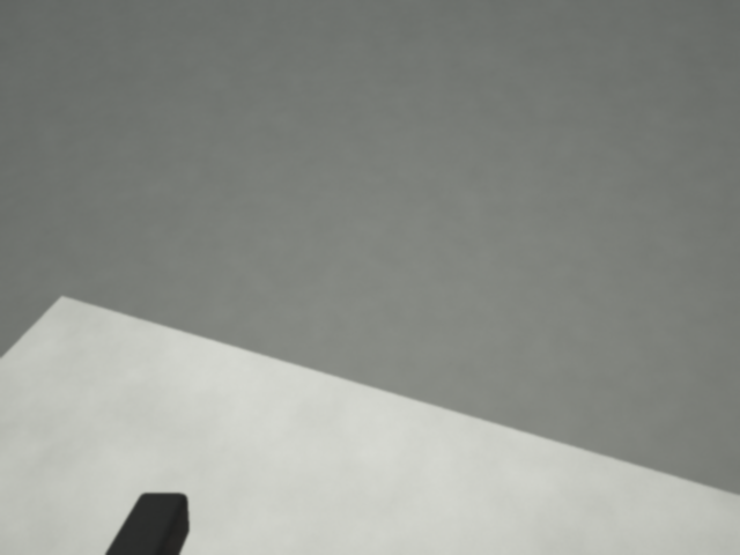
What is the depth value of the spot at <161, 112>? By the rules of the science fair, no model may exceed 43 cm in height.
269.1 cm
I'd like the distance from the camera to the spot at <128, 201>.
226.6 cm
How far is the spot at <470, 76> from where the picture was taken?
252.8 cm
